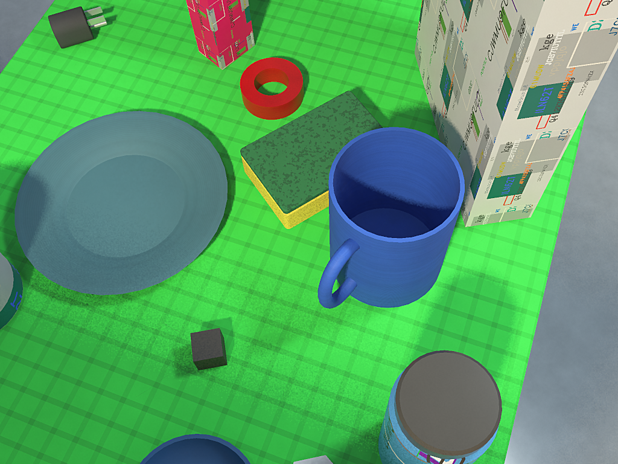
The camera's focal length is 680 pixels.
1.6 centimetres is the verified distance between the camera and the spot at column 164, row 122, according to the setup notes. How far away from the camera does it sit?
Roughly 61.3 centimetres. The 1.6 centimetres figure must have the wrong number or unit.
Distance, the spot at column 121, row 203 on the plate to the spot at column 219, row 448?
23 centimetres
